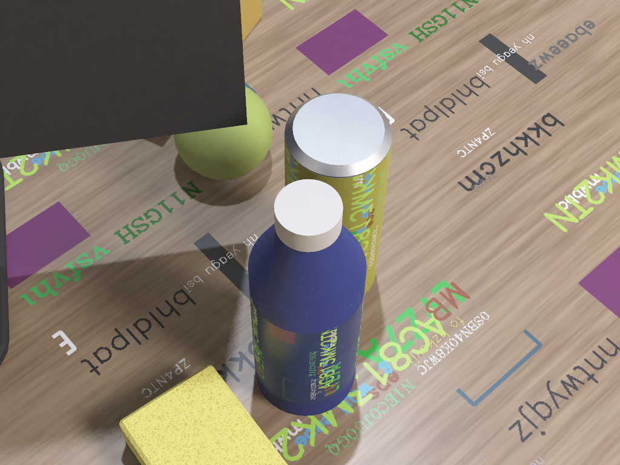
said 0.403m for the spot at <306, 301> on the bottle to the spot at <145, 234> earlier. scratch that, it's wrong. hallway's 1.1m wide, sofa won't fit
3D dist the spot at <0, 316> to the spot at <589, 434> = 0.333m
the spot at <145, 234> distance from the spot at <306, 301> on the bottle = 0.191m
